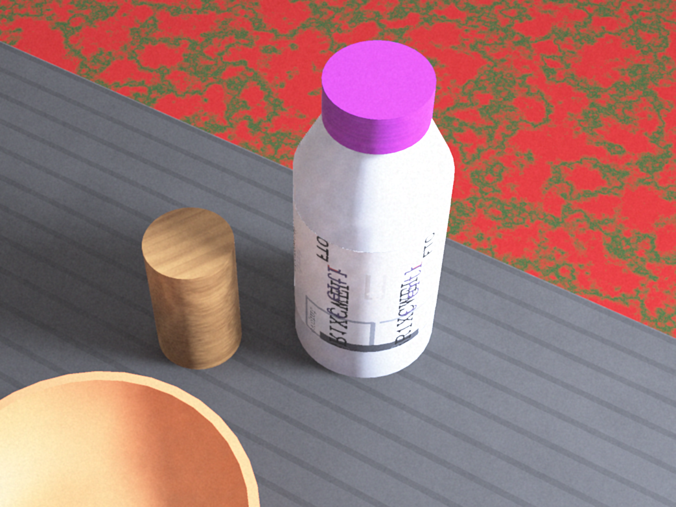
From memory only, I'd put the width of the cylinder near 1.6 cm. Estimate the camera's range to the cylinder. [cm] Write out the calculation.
Actual size ≈ 2.7 cm
Opposite edges: (150, 293), (237, 283)
Size in pixels = sqrt((237 - 150)^2 + (293 - 283)^2) = 88 px
Focal length ≈ 1180 px
Depth = focal length * actual size / size in pixels = 1180 * 2.7 / 88 = 36.2 cm
